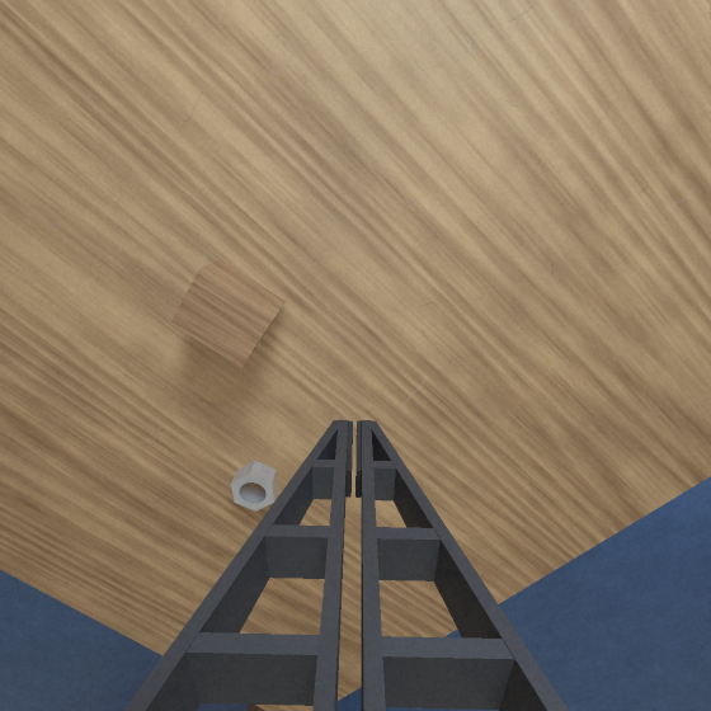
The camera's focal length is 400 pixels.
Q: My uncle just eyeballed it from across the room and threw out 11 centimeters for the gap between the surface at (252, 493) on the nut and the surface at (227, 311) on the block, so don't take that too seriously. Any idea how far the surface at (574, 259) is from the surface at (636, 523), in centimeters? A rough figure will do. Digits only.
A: 119
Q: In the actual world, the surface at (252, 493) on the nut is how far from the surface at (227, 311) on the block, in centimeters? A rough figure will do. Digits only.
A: 13
